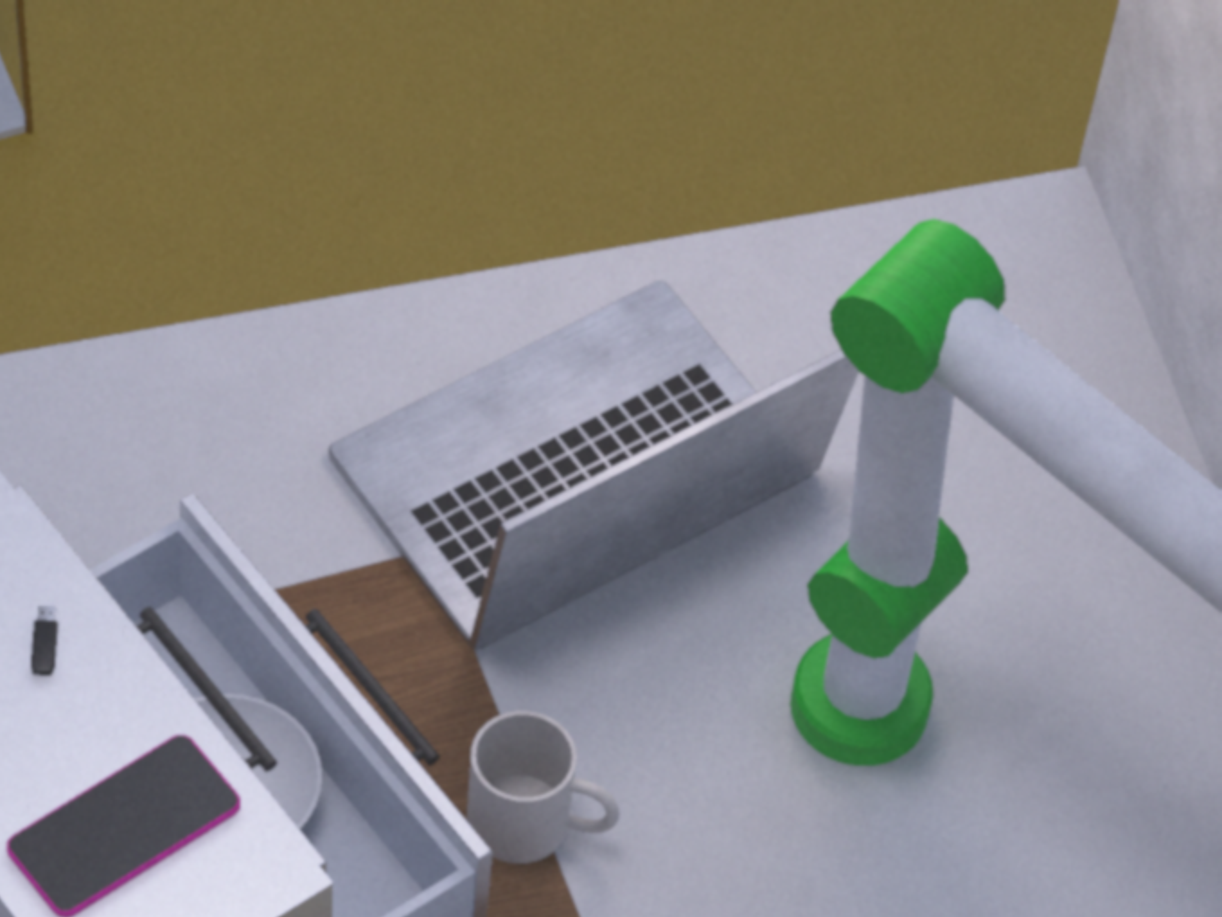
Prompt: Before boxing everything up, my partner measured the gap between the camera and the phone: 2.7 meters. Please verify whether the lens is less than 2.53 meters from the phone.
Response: No

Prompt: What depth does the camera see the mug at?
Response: 3.03 meters

